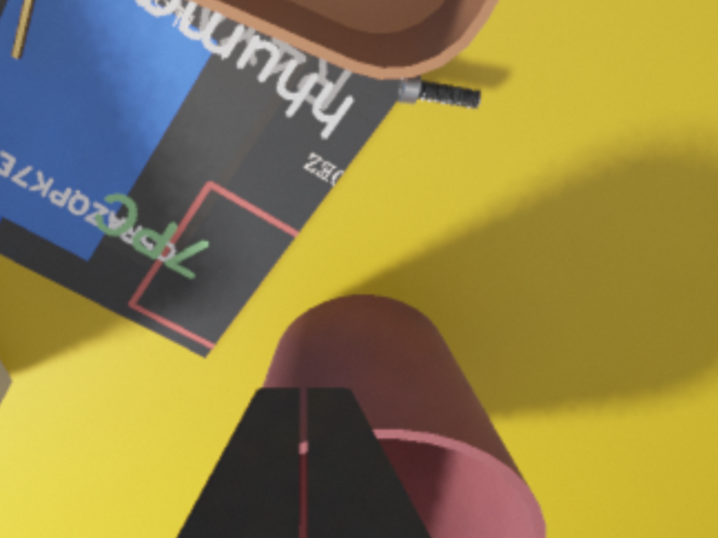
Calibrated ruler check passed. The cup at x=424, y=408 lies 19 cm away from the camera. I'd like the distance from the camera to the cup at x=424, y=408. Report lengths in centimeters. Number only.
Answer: 19
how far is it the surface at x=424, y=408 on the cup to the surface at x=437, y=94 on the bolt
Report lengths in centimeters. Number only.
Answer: 8.6
